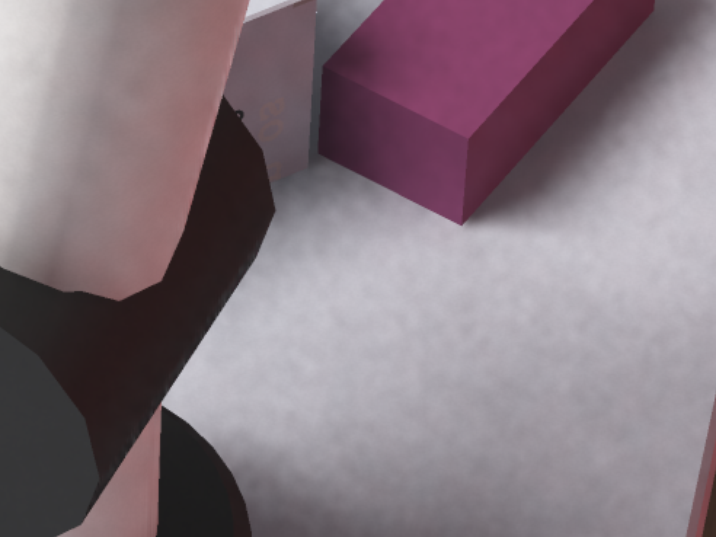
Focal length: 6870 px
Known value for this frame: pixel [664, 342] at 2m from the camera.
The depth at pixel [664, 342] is 2m.
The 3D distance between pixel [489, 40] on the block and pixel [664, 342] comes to 0.1m.
